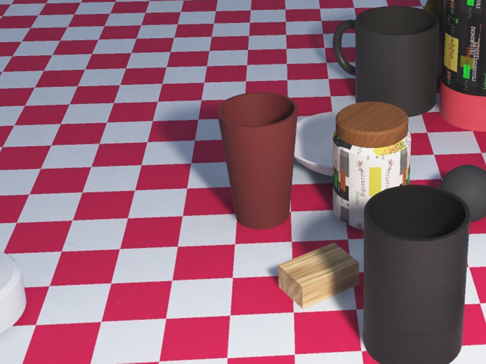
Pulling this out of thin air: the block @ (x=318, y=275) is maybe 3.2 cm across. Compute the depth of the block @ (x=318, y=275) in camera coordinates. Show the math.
Real size ≈ 3.9 cm
Opposite edges: (309, 252), (329, 297)
Size in the image = √((329 − 309)² + (297 − 252)²) = 49 px
Focal length ≈ 960 px
Depth = focal length × real size ÷ size in the image = 960 × 3.9 ÷ 49 = 76.4 cm
